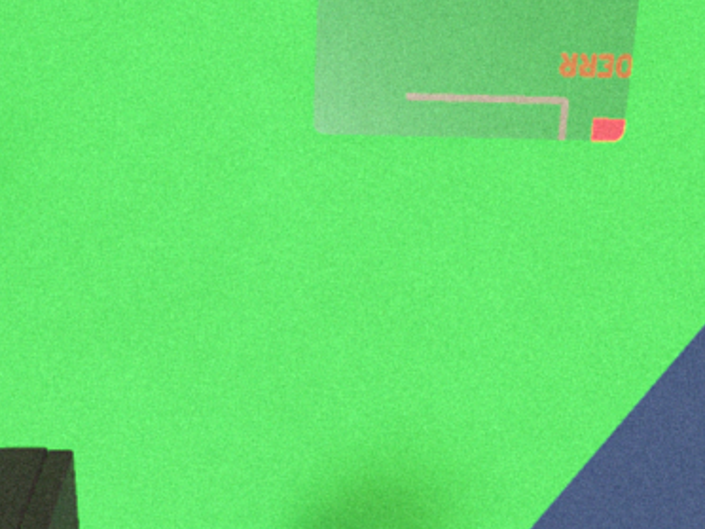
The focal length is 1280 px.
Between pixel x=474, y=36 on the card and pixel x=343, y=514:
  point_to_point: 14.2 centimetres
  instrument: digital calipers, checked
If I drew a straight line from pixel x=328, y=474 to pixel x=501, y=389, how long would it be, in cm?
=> 5.5
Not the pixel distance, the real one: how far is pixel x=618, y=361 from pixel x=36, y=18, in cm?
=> 18.1
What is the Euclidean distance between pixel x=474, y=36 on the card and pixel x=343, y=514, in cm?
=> 14.2
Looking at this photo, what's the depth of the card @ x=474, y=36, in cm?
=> 32.2
